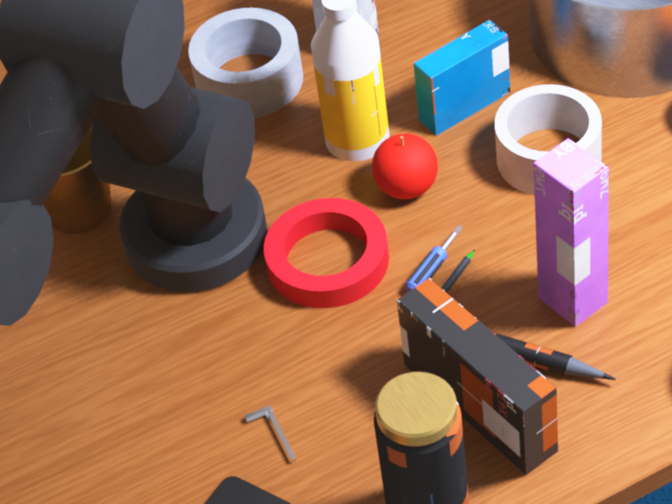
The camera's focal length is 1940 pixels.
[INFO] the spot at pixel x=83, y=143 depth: 1.82 m
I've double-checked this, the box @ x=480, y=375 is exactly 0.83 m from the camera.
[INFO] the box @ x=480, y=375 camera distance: 0.83 m
